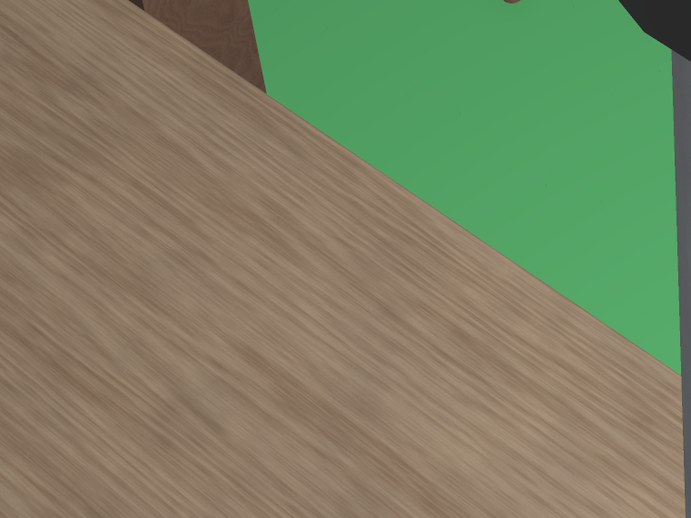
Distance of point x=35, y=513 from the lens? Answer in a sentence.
Point x=35, y=513 sits 110.8 centimetres from the camera.
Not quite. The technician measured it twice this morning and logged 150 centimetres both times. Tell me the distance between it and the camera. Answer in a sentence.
Point x=35, y=513 sits 150 centimetres from the camera.
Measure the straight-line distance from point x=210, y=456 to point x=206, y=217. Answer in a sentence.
The segment joining point x=210, y=456 and point x=206, y=217 has a length of 23.4 centimetres.
